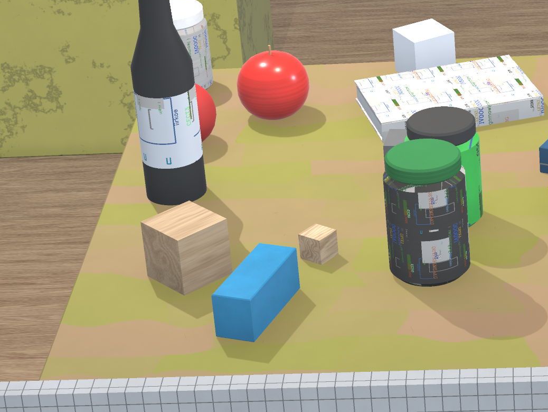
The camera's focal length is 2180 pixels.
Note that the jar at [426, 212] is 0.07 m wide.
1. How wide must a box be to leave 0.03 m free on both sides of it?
0.13 m
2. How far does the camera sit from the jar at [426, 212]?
1.86 m
